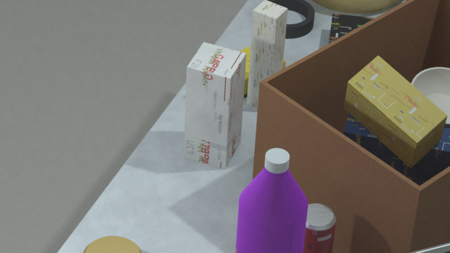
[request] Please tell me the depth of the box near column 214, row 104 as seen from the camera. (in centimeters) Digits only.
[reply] 221
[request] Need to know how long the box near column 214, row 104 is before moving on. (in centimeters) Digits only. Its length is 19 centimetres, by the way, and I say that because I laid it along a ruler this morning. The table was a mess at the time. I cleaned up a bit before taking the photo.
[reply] 19
